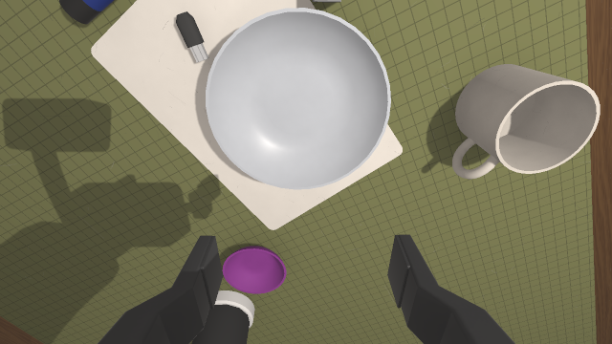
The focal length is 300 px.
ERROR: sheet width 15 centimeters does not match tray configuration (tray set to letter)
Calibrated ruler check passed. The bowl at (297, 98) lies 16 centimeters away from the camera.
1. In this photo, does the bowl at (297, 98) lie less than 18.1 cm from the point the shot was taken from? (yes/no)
Yes
